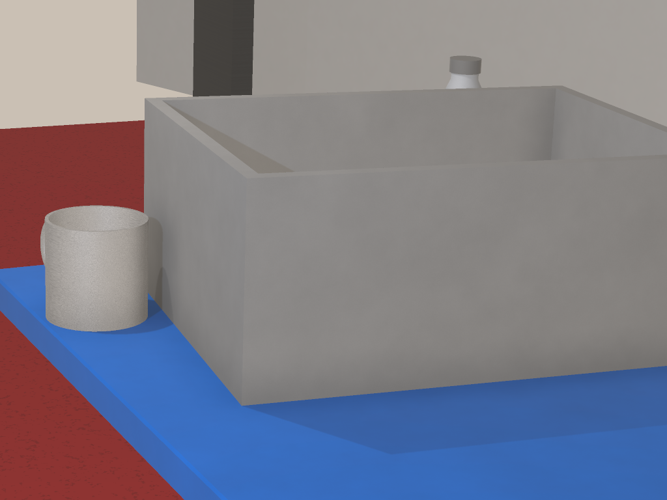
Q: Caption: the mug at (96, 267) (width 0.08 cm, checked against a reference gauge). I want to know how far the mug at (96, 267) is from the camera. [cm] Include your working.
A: 0.08 cm can't be right, so I'll go by the picture.
Physical size ≈ 8.3 cm
Edges: (45, 268), (147, 268)
Size in pixels = 147 − 45 = 102 px
Focal length ≈ 1710 px
Depth = focal length × physical size ÷ size in pixels = 1710 × 8.3 ÷ 102 = 139.1 cm
